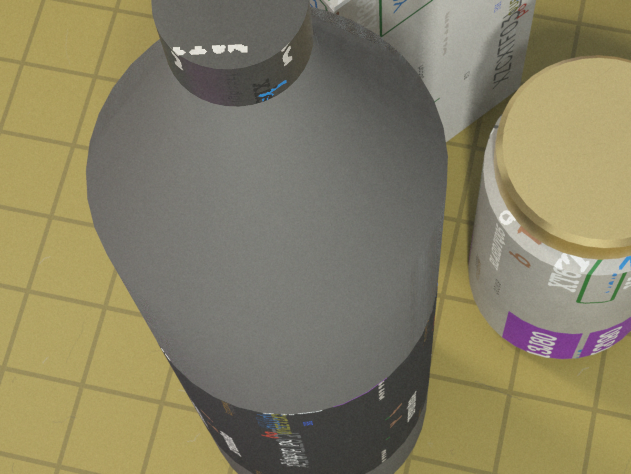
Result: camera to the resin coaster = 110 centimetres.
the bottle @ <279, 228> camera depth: 30 centimetres.
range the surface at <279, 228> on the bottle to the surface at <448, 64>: 23.5 centimetres.
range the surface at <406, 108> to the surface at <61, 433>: 28.5 centimetres.
